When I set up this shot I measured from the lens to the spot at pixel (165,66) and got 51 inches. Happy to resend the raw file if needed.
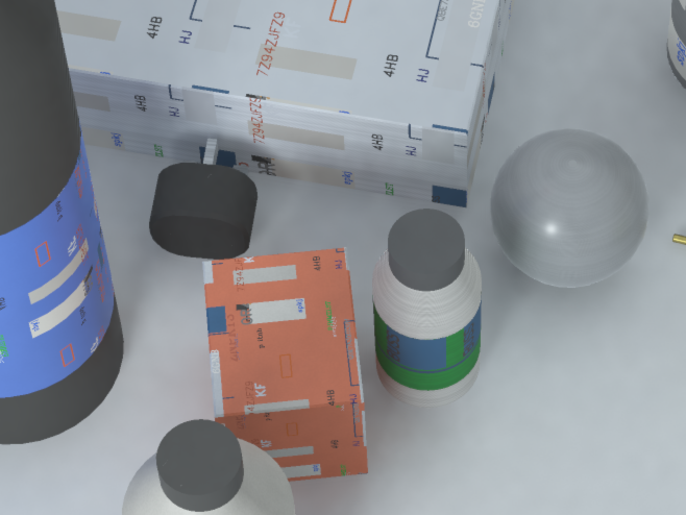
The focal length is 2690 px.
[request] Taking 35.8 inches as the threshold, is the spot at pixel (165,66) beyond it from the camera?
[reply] Yep.
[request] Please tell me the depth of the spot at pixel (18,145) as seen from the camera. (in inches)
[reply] 42.3 inches.
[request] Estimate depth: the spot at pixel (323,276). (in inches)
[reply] 48.2 inches.
